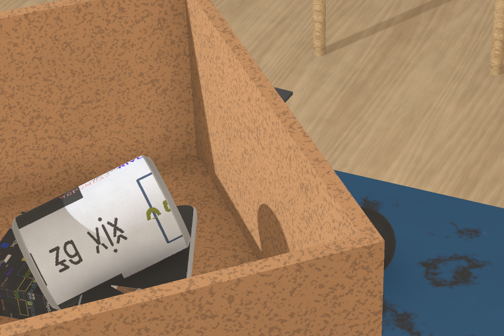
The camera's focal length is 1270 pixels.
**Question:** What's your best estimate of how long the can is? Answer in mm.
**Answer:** 109

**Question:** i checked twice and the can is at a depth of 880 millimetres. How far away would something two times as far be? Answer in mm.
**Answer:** 1760

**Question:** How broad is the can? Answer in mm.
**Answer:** 73

